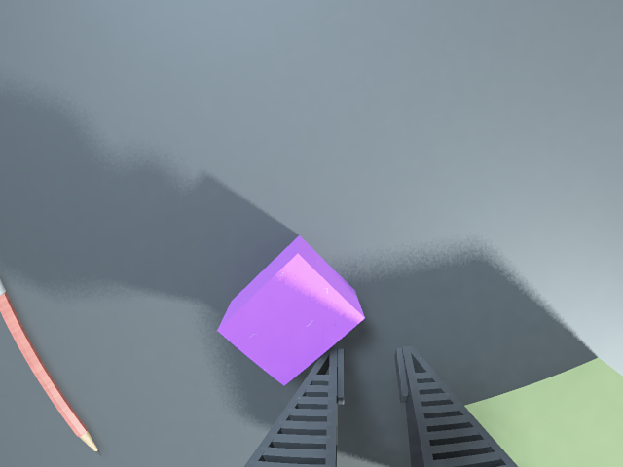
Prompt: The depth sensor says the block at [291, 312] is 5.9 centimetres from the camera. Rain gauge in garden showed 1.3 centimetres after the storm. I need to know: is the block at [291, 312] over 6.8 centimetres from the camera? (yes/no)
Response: no

